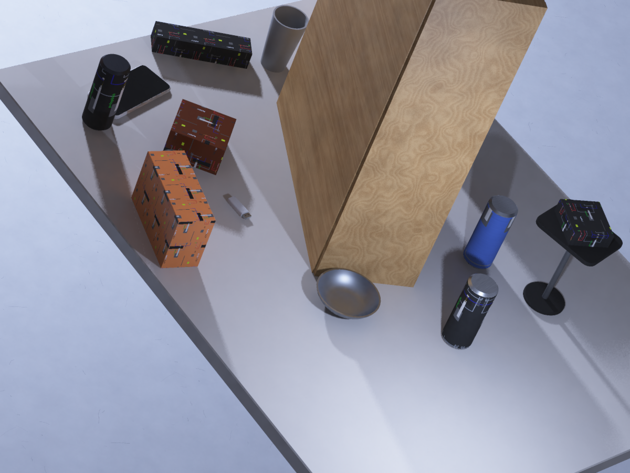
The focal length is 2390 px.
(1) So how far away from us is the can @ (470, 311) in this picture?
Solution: 3.88 m
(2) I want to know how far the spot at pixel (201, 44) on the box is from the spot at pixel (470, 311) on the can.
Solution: 0.75 m
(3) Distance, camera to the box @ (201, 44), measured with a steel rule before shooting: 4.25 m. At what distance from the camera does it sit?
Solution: 4.25 m
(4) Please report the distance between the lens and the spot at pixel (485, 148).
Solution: 4.35 m
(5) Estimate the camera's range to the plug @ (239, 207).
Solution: 4.01 m
